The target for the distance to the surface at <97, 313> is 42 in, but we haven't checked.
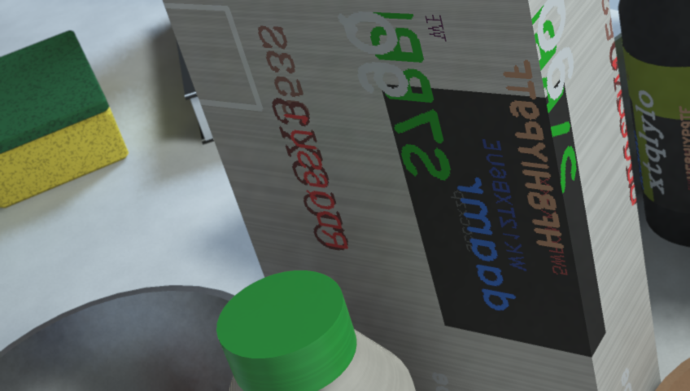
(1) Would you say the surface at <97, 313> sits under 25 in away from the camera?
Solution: yes
